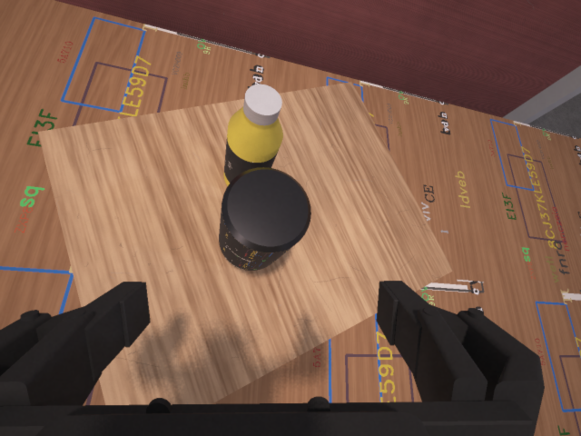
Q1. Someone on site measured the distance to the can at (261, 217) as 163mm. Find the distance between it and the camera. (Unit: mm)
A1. 163

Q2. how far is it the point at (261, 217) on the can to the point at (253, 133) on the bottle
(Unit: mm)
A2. 56

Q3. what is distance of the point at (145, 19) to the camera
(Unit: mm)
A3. 450

